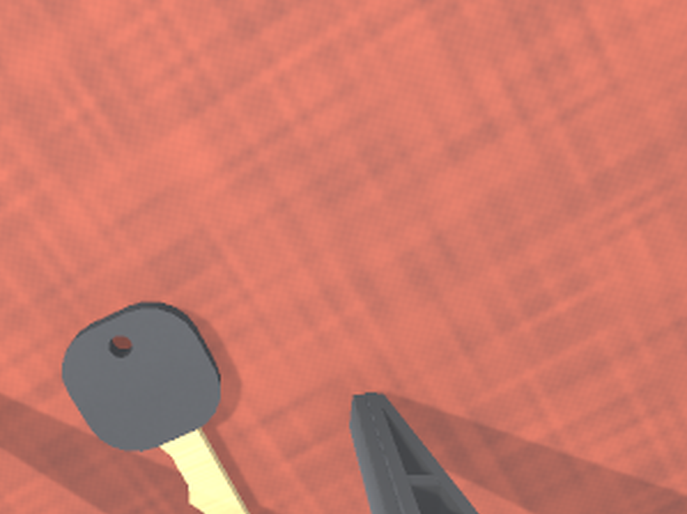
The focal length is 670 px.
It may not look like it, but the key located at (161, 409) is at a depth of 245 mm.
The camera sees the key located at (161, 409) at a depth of 245 mm.
